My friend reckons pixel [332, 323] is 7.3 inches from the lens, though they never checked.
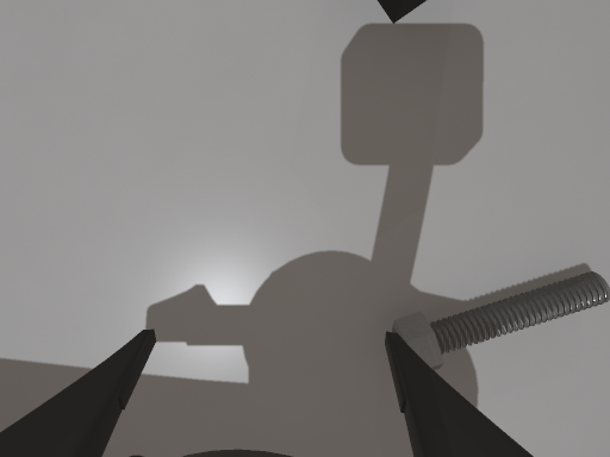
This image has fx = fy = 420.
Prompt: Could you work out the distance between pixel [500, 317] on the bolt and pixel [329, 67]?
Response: 4.3 inches.

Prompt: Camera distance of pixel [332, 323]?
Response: 6.2 inches.

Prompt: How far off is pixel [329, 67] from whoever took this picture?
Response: 6.1 inches.

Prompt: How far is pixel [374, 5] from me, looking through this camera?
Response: 6.1 inches.

